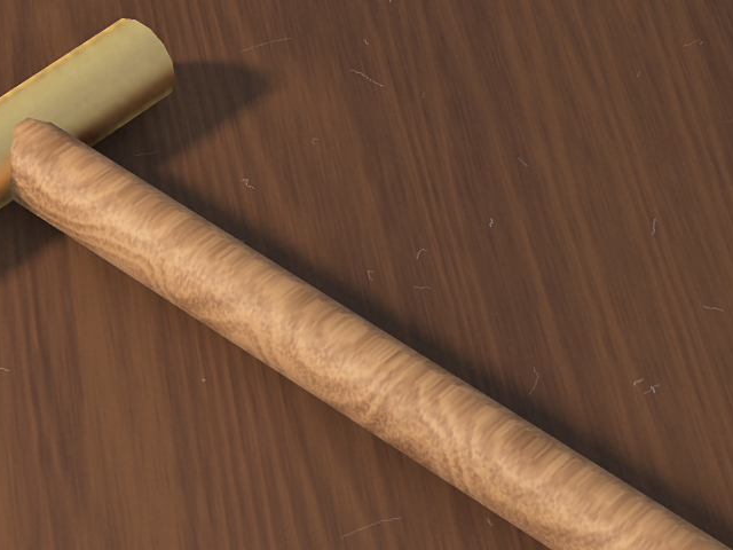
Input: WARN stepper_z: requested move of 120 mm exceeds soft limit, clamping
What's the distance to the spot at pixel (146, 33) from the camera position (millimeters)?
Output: 864 mm
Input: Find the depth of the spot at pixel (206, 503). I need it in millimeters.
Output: 766 mm
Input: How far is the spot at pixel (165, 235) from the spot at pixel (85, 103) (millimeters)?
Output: 63 mm
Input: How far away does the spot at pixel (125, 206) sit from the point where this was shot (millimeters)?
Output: 811 mm
